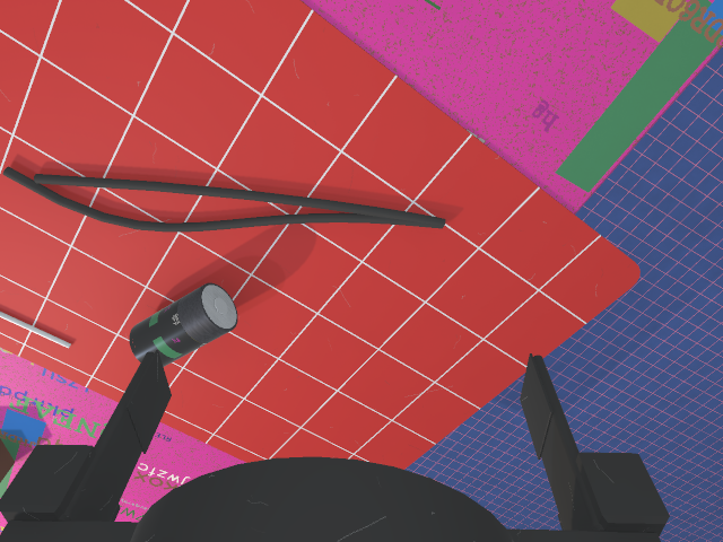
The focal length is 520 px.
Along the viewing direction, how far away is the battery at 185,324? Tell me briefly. It's about 31.1 centimeters away.
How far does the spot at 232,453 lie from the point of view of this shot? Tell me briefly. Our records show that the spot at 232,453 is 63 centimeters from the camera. No need to estimate: it's 63 centimeters.
